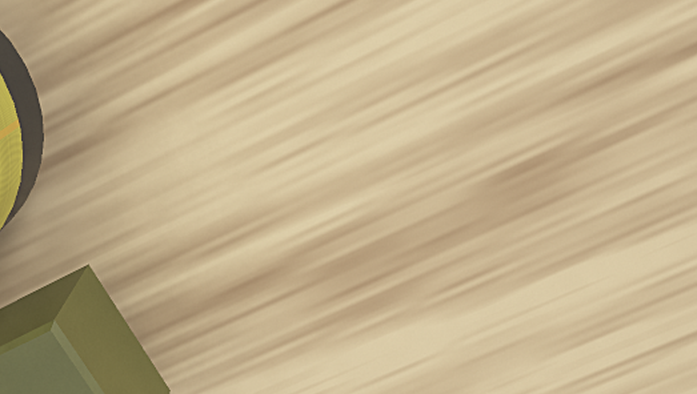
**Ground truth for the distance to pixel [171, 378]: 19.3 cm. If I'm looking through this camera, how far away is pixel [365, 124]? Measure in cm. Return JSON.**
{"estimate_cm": 17.8}

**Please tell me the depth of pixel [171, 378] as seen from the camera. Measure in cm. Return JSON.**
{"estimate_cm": 19.3}

